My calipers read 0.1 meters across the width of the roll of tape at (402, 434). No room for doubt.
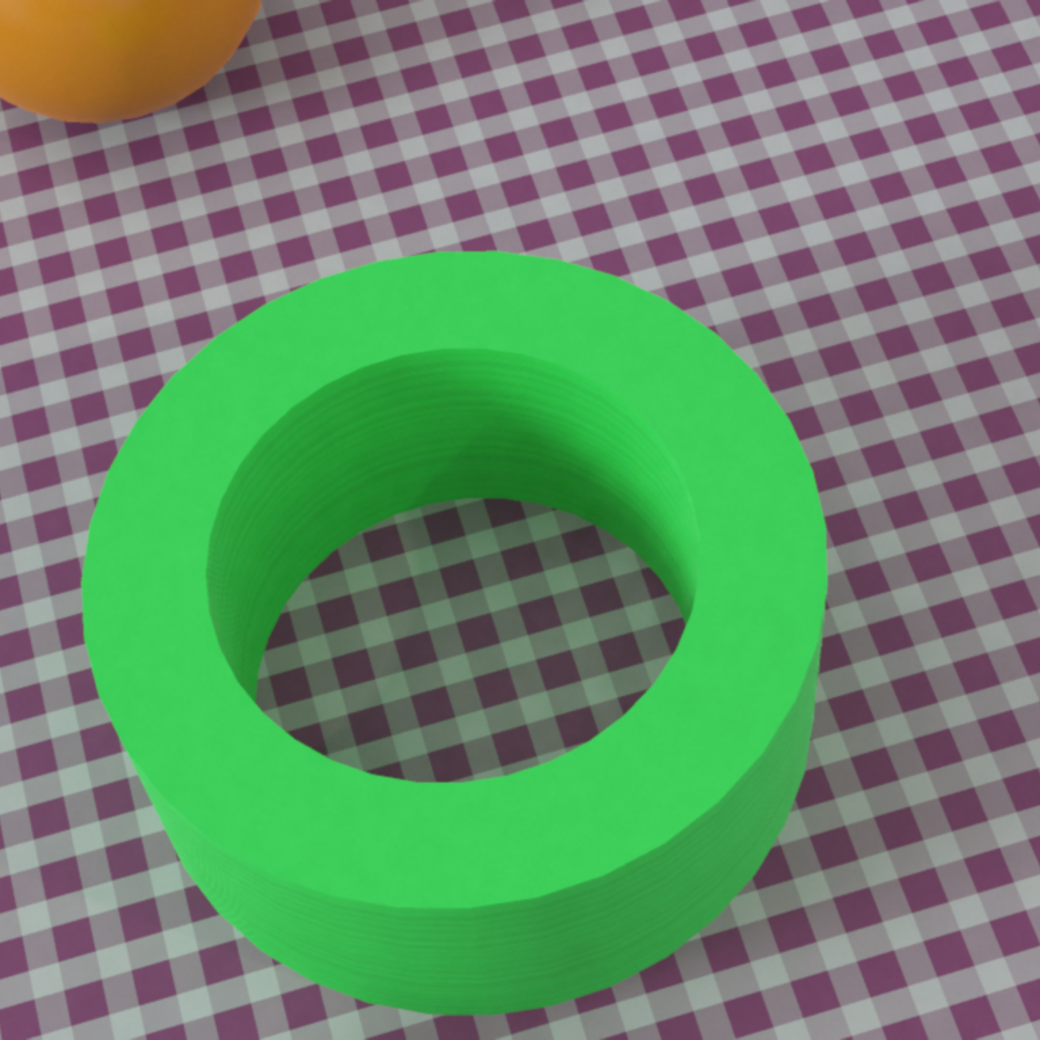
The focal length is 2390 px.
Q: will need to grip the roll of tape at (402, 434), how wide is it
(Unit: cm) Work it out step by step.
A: True span = 10.0 cm (given)
There's nothing to calculate: the width is 10.0 cm.
